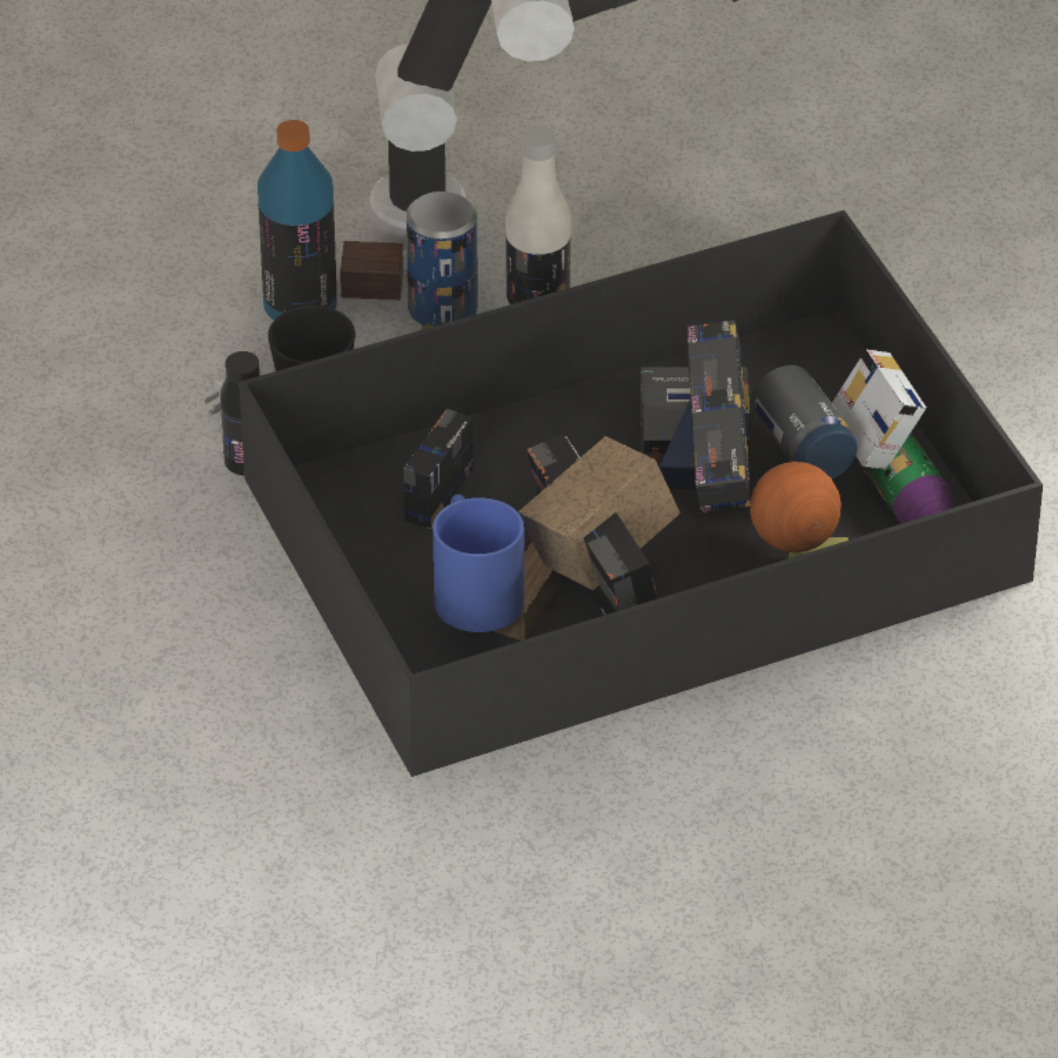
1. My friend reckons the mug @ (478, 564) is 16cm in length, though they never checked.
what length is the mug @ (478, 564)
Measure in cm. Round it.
I'd say 12cm.
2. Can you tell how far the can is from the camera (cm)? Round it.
450cm, roughly.
